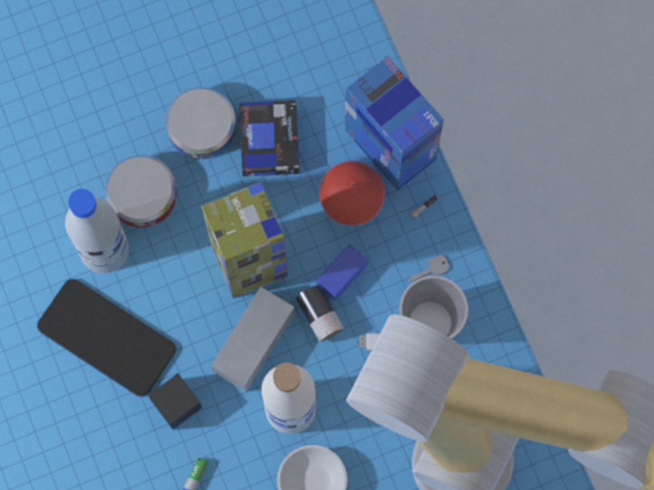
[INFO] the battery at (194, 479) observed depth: 7.7 ft.
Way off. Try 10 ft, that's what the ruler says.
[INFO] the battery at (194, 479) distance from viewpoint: 10 ft.
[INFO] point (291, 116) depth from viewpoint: 10.4 ft.
